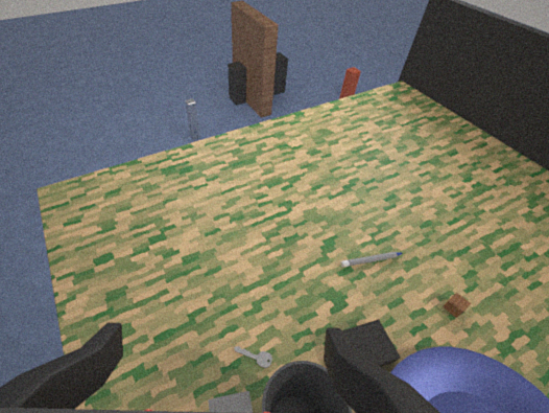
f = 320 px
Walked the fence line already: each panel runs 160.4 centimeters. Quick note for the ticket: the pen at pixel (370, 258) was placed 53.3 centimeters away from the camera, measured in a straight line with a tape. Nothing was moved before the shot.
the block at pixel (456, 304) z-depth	47.5 centimeters
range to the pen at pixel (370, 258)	53.3 centimeters
